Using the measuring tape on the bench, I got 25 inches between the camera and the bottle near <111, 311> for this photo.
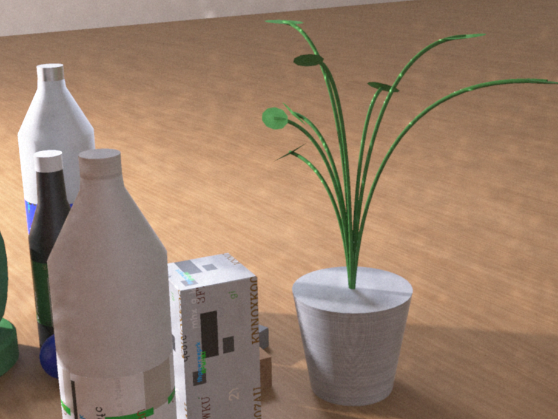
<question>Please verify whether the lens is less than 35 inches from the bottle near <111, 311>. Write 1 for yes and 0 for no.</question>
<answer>1</answer>
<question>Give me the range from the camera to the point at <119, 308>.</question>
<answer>25 inches</answer>
